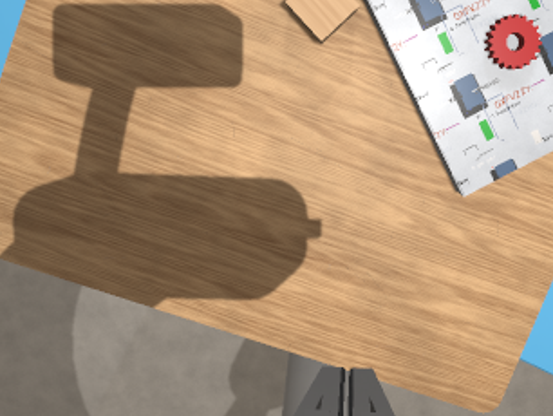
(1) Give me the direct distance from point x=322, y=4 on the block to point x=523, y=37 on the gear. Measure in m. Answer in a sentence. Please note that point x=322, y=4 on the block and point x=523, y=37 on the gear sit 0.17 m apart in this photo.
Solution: A straight line from point x=322, y=4 on the block to point x=523, y=37 on the gear would be 0.17 m long.
